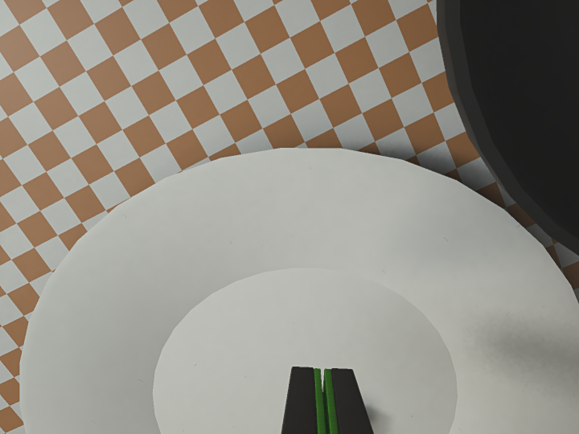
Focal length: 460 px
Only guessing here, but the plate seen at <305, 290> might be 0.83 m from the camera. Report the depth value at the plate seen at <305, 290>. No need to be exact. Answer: 0.17 m
